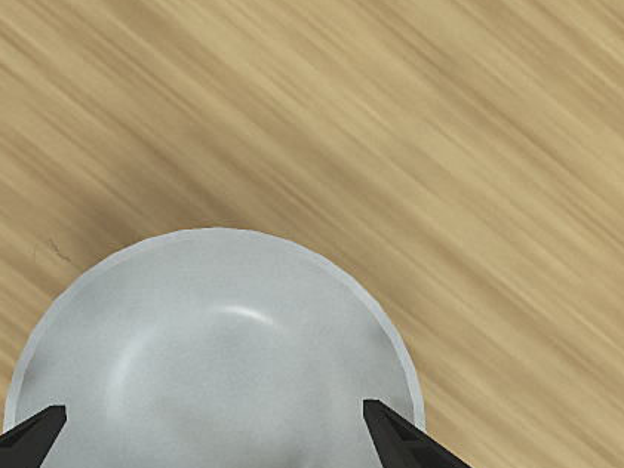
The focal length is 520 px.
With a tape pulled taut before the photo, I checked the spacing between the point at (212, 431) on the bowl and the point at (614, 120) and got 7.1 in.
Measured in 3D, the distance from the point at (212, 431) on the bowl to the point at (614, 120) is 7.1 in.
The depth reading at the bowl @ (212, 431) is 6.8 in.
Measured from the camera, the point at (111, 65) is 7 in away.
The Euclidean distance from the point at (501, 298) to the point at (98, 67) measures 6.5 in.
